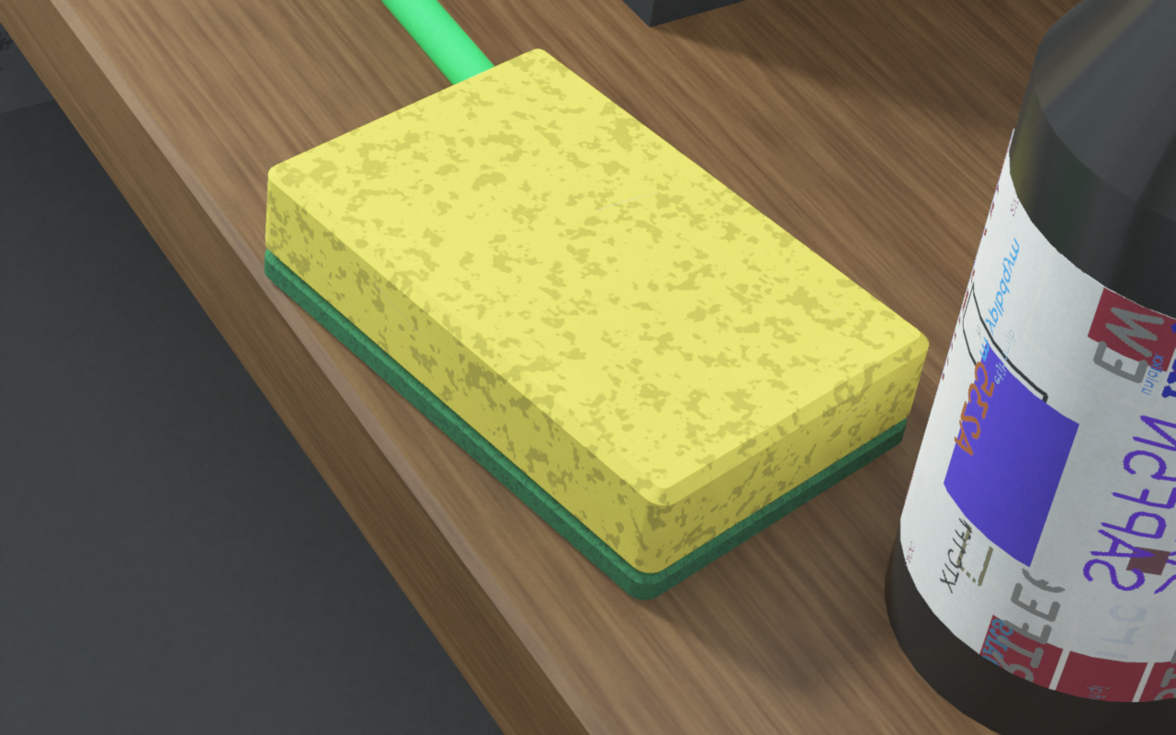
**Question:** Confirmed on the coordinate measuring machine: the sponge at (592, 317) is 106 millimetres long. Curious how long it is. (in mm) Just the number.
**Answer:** 106

